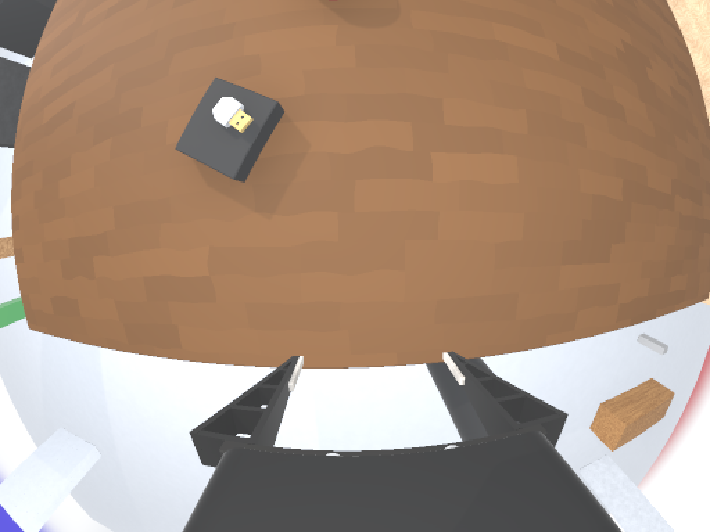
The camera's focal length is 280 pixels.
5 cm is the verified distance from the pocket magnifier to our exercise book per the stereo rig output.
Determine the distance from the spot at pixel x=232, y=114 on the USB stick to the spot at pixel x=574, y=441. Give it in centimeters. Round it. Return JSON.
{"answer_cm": 253}
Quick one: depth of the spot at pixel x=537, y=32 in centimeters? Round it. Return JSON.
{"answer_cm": 17}
